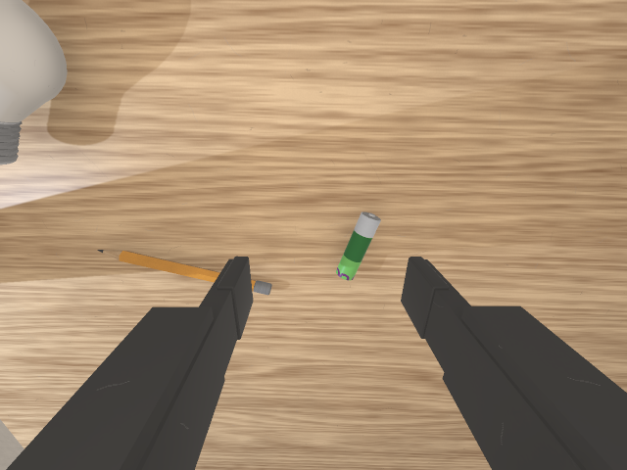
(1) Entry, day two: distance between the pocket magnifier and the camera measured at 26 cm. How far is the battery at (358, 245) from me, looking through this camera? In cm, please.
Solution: 16.6 cm
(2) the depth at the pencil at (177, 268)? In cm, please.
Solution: 18.3 cm
